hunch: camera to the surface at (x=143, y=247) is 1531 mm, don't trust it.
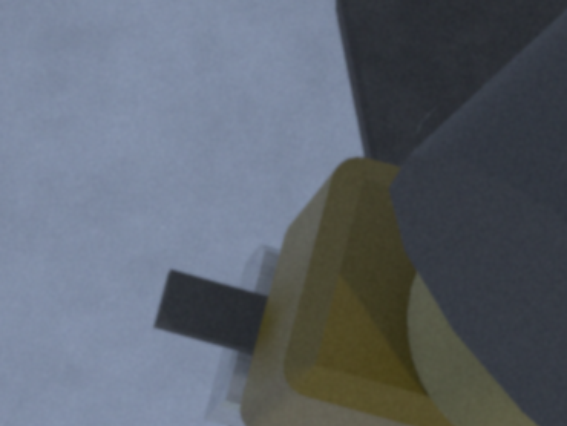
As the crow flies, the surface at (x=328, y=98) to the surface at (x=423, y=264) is 1651 mm.
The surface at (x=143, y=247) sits 2026 mm from the camera.
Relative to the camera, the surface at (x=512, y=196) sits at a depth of 379 mm.
